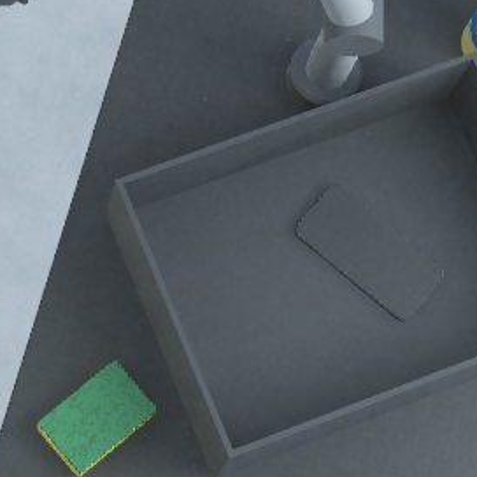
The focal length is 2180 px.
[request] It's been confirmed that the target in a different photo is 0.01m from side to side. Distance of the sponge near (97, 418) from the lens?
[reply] The depth is 2.2m.
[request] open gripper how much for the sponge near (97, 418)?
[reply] That'd be about 0.07m.
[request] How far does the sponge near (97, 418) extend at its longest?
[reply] Roughly 0.11m.
